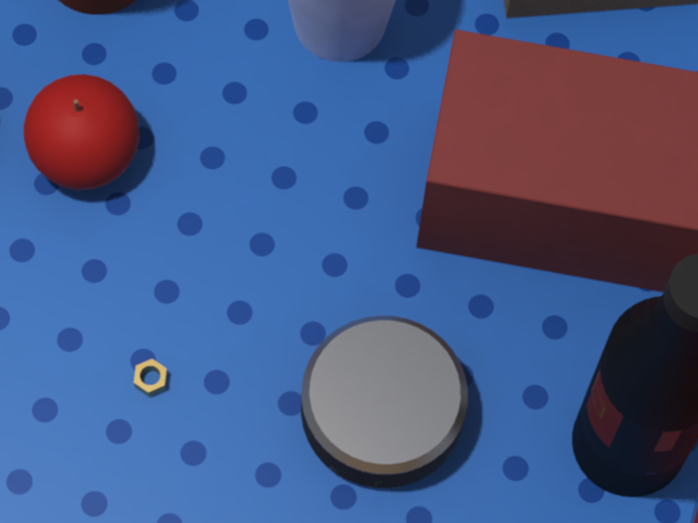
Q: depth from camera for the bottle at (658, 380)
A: 42.6 inches
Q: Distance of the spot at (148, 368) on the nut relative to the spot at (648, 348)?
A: 11.5 inches
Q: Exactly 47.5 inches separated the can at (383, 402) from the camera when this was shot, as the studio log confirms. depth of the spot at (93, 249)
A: 50 inches
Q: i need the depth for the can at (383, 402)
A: 47.5 inches
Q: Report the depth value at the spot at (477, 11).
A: 52.3 inches
